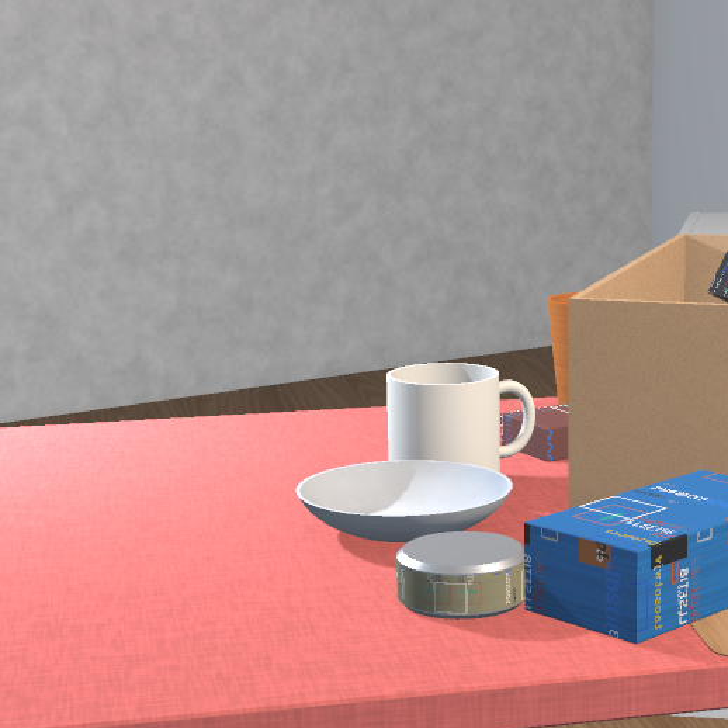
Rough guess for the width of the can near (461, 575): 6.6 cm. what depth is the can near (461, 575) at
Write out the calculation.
True size ≈ 8.0 cm
Edge pixels: (397, 575), (523, 575)
Apparent size = 523 - 397 = 126 px
Focal length ≈ 1770 px
Distance from the camera = focal length × true size / apparent size = 1770 × 8.0 / 126 = 112.4 cm
